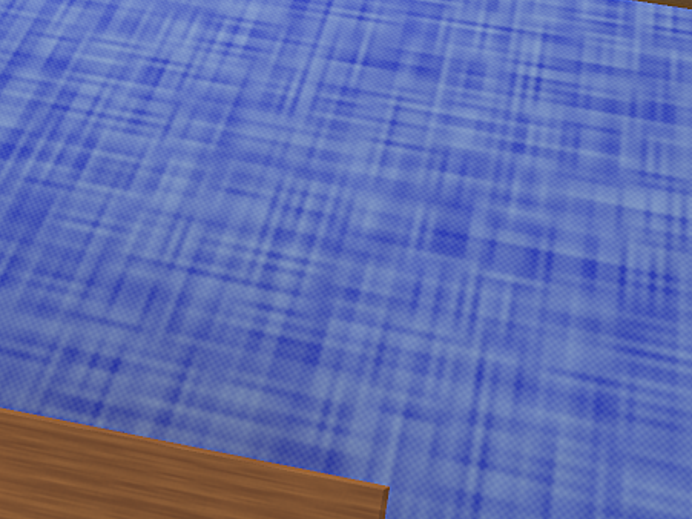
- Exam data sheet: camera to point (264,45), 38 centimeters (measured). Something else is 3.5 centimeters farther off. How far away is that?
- 41.5 centimeters
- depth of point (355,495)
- 20.6 centimeters
